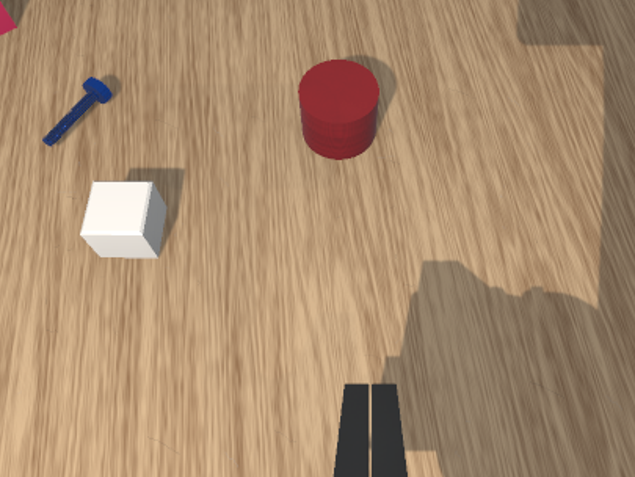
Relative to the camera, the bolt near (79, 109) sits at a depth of 0.312 m.
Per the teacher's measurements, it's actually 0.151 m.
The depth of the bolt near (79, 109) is 0.151 m.
